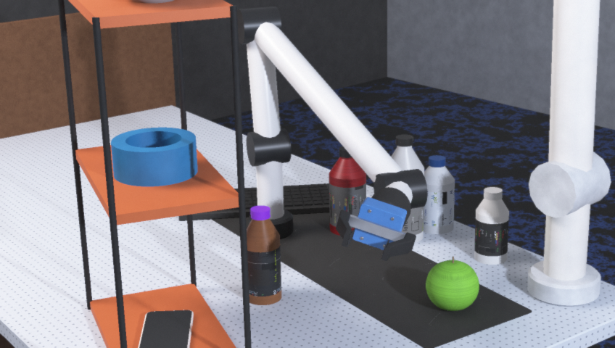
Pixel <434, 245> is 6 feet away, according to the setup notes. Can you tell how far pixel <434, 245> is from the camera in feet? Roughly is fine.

6

